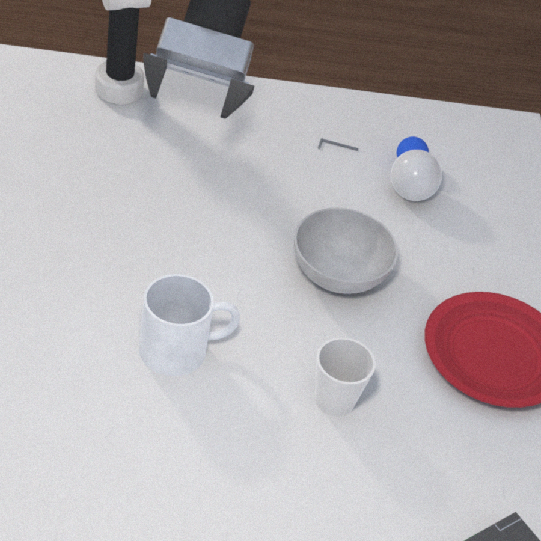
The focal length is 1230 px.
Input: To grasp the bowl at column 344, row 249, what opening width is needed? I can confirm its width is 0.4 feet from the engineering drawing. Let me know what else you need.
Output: 0.4 feet
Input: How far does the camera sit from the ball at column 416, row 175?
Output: 5 feet
